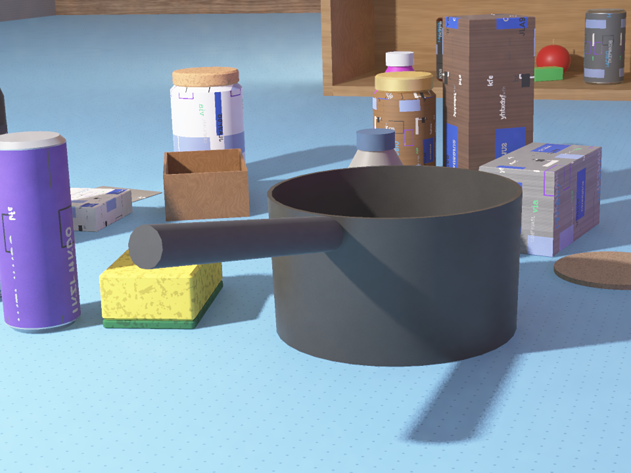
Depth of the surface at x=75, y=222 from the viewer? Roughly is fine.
Around 106 centimetres.
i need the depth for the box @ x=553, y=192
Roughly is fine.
The box @ x=553, y=192 sits about 91 centimetres away.
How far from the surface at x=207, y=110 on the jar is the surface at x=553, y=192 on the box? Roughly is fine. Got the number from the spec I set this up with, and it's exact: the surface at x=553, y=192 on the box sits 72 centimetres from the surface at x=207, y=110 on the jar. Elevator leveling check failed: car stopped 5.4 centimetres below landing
It's 72 centimetres, as stated.
